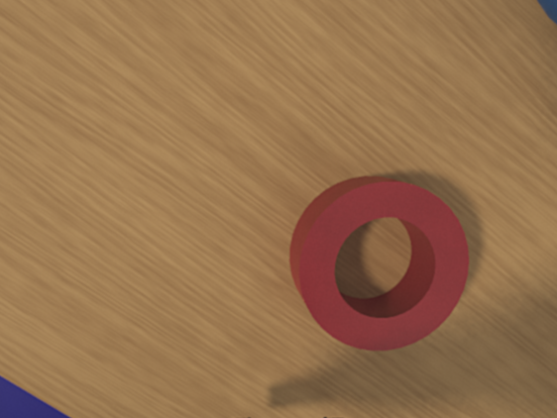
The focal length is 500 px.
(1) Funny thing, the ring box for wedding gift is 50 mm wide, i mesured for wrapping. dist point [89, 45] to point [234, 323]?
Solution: 100 mm.
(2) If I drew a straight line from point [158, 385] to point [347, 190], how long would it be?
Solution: 93 mm.
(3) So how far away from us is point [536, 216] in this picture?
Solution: 179 mm.
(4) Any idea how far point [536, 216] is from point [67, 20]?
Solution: 168 mm.
